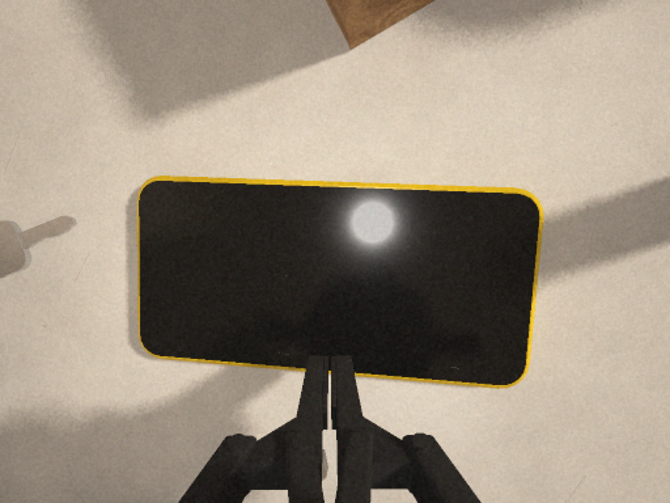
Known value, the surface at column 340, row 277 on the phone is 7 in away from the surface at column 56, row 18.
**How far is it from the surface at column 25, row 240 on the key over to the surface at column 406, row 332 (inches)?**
7 in

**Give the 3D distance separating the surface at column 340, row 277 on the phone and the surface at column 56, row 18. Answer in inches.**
7 in

